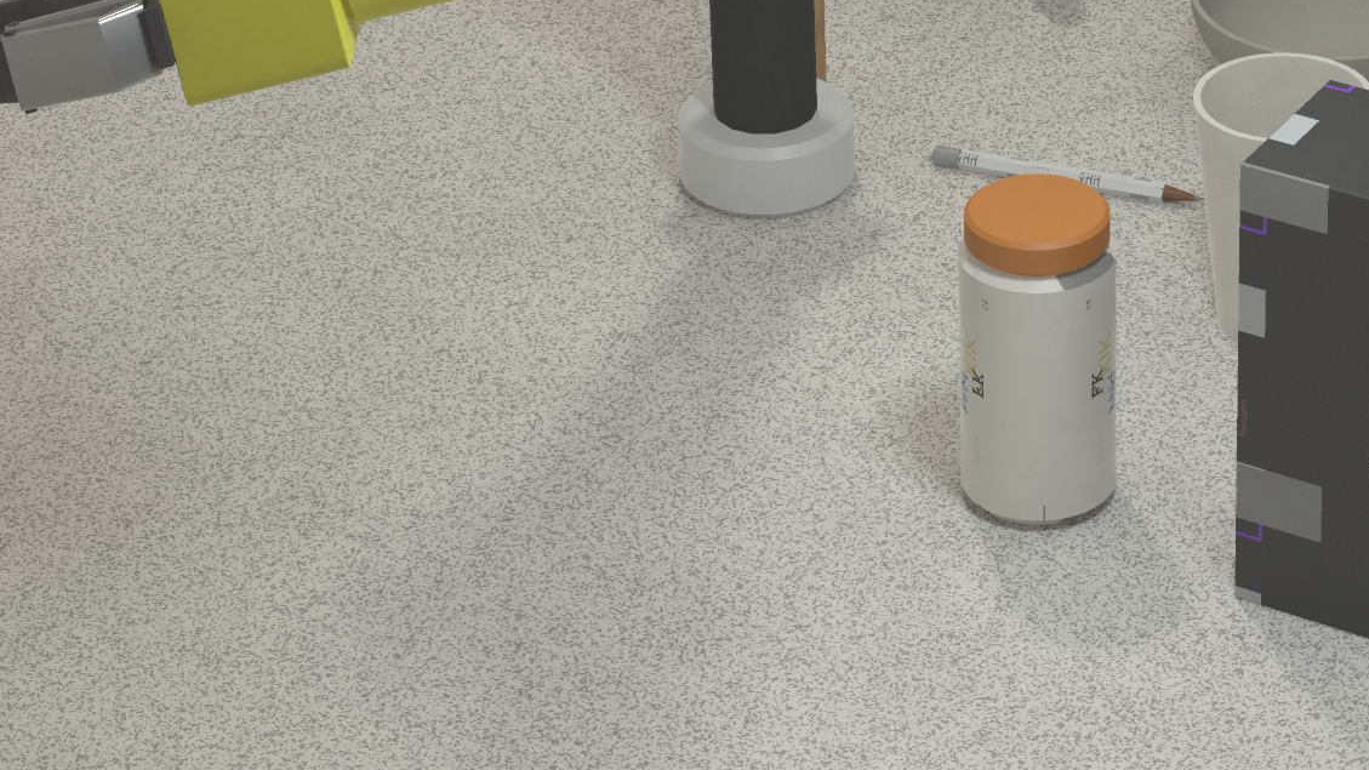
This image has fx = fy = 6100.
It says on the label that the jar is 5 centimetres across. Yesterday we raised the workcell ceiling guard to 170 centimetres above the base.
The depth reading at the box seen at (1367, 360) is 186 centimetres.
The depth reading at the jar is 194 centimetres.
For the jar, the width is 5 centimetres.
